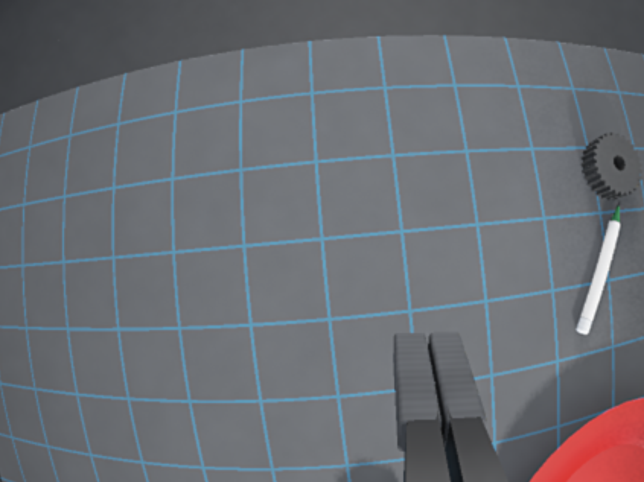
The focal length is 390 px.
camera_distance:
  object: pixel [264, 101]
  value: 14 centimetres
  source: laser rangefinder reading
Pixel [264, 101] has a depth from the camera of 14 centimetres.
